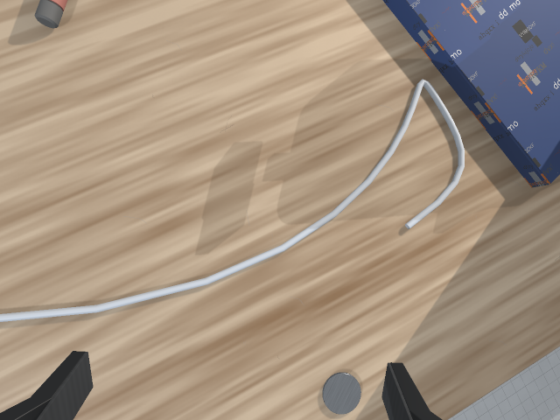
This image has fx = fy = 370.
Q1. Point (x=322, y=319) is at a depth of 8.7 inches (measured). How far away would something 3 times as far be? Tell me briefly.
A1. That would be 26.1 inches.

